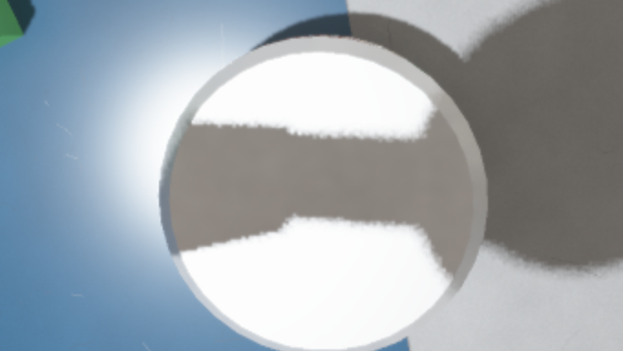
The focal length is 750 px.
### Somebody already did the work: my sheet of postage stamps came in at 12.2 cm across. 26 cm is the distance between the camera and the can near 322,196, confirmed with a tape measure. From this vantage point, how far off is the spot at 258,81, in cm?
25.3

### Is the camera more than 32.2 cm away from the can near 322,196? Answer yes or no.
No

